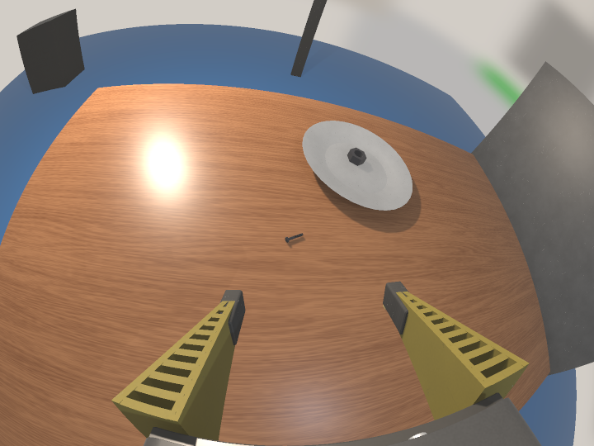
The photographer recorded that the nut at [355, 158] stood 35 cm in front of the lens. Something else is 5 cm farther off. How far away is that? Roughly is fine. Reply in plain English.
Going by the figure you gave, it's 40 cm.
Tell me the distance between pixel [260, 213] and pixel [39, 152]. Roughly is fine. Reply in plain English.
It comes to 168 cm.
